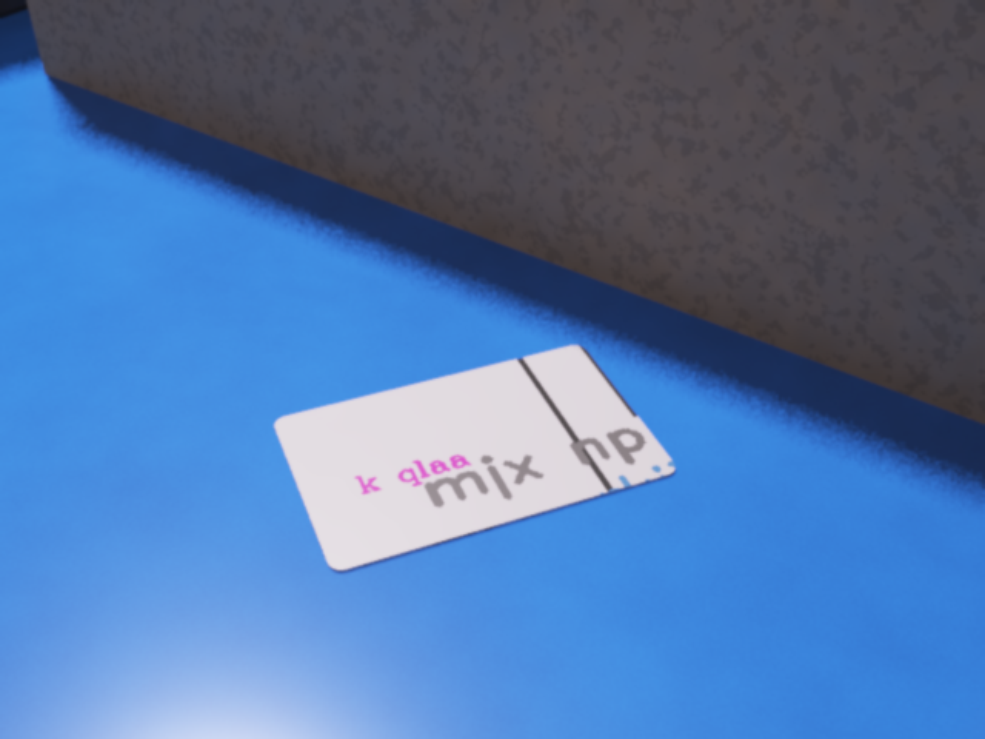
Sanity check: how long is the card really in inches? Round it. 3 in
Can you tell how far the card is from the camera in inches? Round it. 11 in
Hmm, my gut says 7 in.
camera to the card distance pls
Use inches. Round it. 11 in
